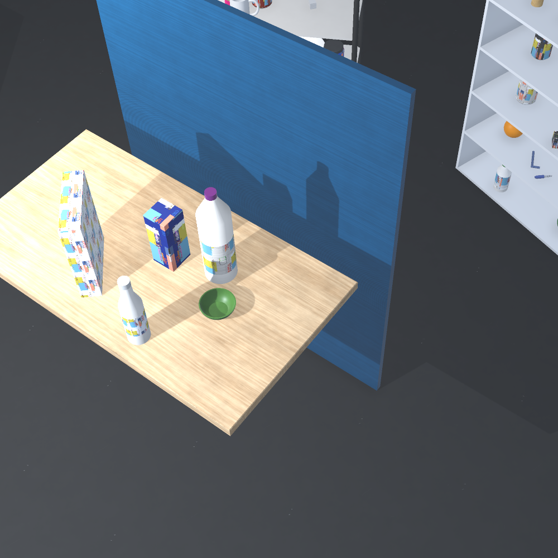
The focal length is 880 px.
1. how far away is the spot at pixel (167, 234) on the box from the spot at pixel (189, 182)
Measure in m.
Around 0.65 metres
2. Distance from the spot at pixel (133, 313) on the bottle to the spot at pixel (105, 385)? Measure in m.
Around 1.03 metres
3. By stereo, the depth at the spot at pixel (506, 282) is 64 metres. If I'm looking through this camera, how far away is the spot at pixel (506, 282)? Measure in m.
64 metres can't be right. It looks like about 3.27 metres.
